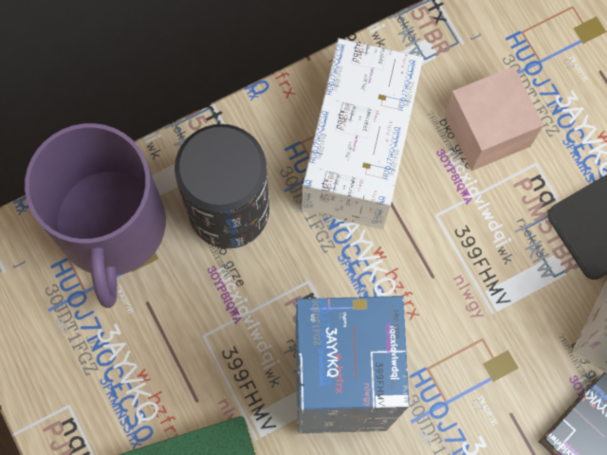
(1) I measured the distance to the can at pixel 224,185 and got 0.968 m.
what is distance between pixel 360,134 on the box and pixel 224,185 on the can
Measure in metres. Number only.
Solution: 0.142
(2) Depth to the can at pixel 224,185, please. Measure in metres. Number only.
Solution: 0.968
